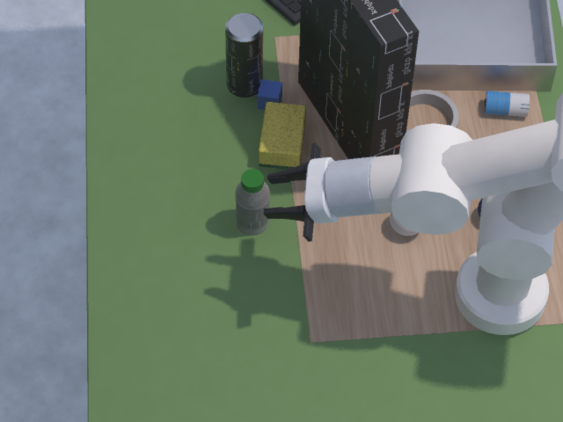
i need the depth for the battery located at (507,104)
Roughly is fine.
2.3 meters
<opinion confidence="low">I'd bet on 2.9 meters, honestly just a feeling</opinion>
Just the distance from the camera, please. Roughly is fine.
2.3 meters
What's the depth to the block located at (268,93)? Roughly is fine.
2.3 meters
